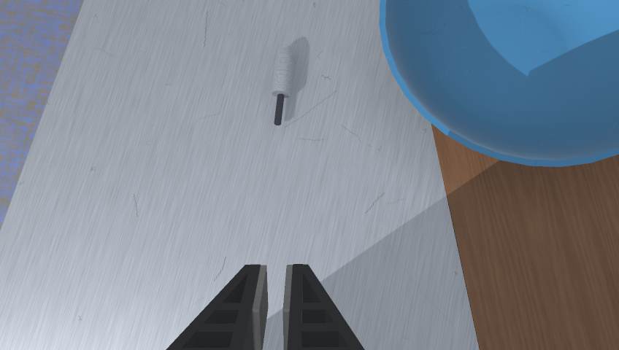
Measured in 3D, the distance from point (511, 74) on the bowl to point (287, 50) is 12.4 centimetres.
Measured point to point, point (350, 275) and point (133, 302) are 11.7 centimetres apart.
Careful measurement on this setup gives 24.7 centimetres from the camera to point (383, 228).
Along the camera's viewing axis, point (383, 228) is 24.7 centimetres out.
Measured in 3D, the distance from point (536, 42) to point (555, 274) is 12.4 centimetres.
